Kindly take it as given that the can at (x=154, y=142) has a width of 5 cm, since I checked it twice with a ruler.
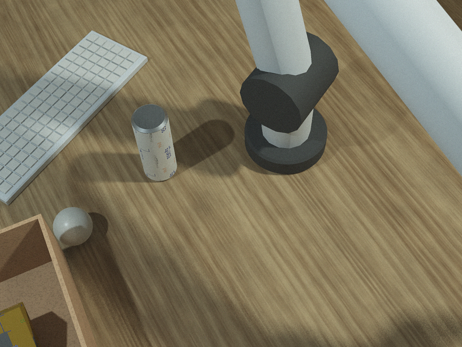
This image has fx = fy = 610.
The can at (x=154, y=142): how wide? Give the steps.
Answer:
Actual size ~ 5.0 cm, as given
So the width is 5.0 cm.
